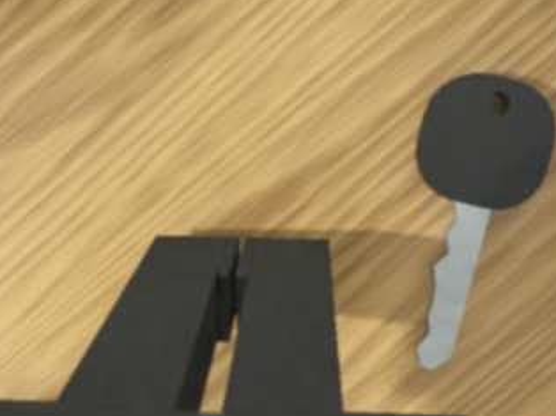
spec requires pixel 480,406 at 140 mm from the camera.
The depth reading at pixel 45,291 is 127 mm.
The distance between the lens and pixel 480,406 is 133 mm.
